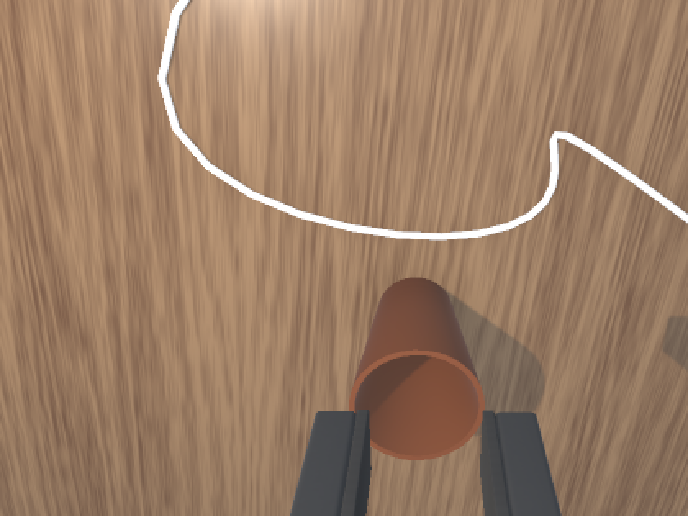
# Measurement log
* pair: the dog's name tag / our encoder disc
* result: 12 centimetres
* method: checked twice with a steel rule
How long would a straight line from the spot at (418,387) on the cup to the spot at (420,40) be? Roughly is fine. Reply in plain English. Approximately 20 centimetres.
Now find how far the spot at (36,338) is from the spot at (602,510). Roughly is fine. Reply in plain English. My estimate is 43 centimetres.
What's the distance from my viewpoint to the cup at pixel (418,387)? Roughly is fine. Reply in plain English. It's roughly 38 centimetres from the lens.
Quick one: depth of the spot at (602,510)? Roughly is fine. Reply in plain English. Approximately 47 centimetres.
